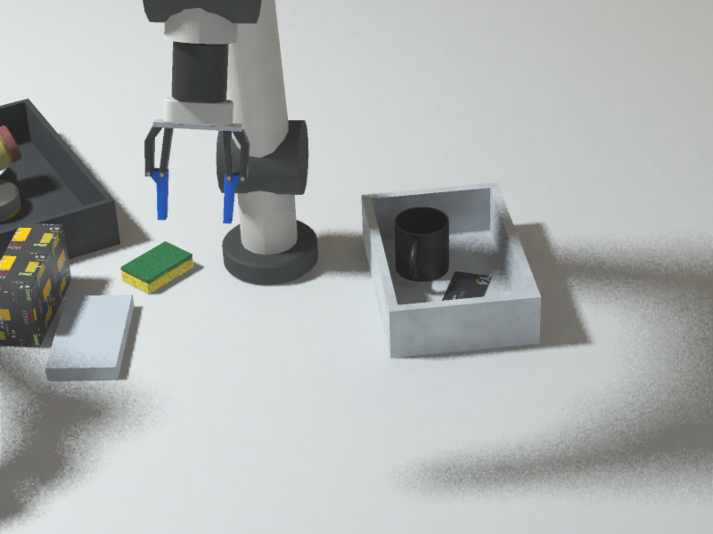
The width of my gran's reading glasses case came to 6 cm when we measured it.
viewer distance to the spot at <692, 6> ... 305 cm.
